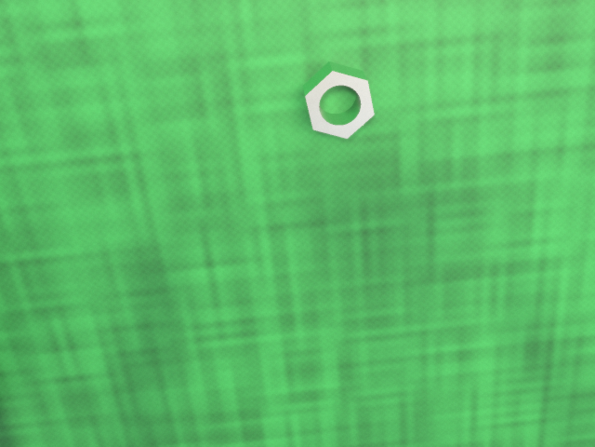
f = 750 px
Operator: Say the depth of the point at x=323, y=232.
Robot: approximately 0.215 m
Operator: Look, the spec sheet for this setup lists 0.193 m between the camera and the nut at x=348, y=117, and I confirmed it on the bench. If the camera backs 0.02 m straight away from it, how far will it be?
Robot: 0.213 m
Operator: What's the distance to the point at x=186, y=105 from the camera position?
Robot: approximately 0.194 m
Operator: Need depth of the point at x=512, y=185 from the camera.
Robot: approximately 0.212 m
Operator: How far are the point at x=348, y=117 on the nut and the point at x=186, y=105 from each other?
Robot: approximately 0.042 m
